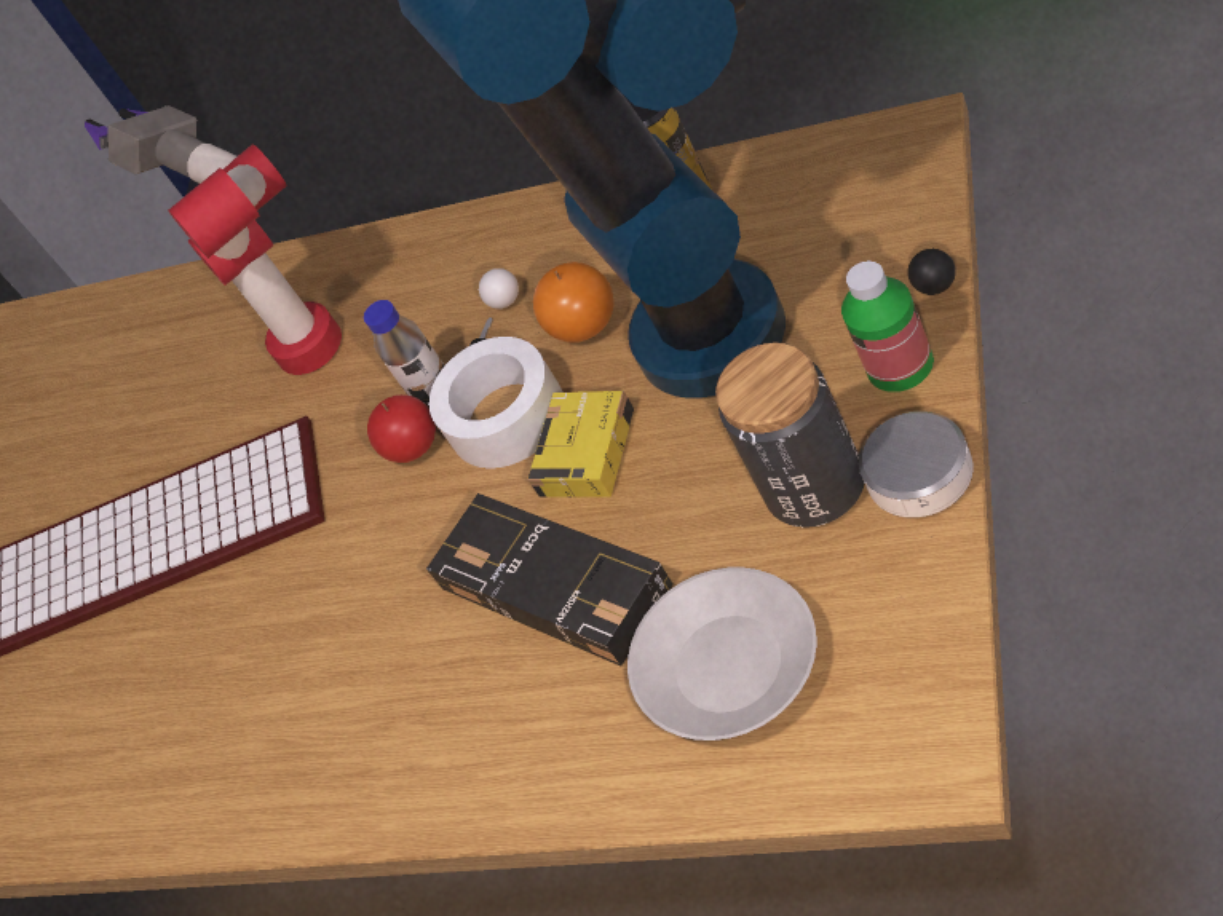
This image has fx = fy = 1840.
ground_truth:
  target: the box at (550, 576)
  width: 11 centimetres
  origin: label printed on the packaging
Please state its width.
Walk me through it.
Physical span ≈ 11.0 cm (your figure)
No estimate is needed, so the answer is 11.0 cm.
